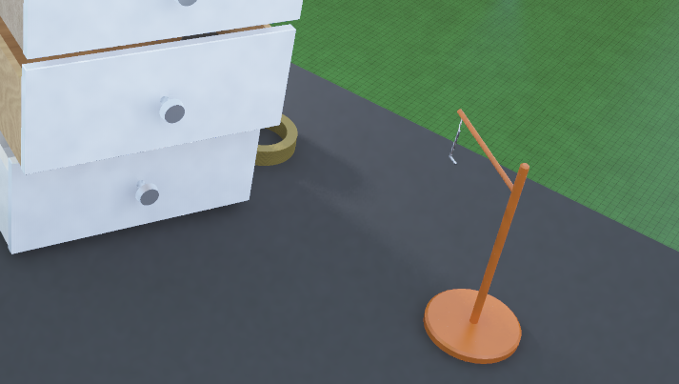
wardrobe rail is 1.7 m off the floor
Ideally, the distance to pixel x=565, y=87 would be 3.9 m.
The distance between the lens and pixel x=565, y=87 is 3.72 m.
